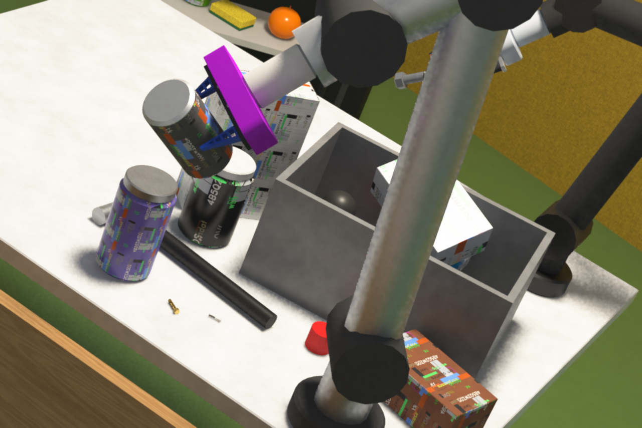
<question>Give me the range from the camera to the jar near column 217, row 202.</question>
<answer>About 2.34 metres</answer>
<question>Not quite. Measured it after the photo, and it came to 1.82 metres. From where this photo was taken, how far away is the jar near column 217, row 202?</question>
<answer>1.82 metres</answer>
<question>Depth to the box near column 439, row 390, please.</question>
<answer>About 1.68 metres</answer>
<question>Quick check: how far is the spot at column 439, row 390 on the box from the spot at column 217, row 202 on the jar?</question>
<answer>About 0.34 metres</answer>
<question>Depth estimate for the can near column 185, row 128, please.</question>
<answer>About 1.41 metres</answer>
